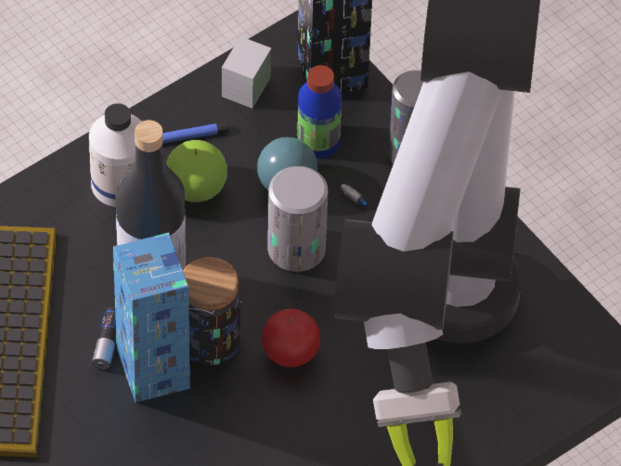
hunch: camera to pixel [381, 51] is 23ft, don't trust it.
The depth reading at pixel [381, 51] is 19.1ft.
